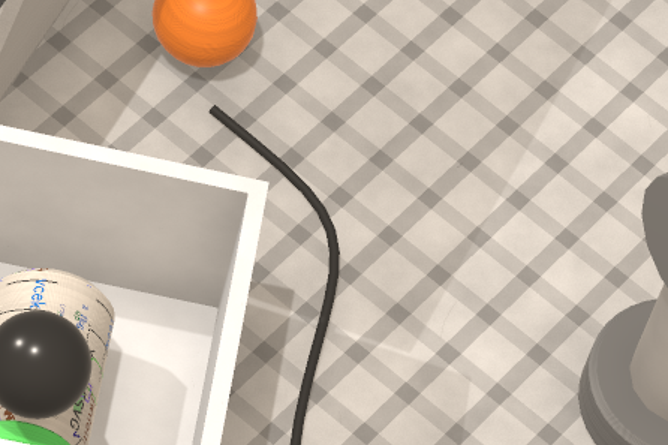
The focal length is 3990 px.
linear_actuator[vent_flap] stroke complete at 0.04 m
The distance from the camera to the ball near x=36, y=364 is 2.06 m.
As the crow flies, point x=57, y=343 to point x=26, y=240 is 0.16 m.
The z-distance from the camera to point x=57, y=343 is 2.07 m.
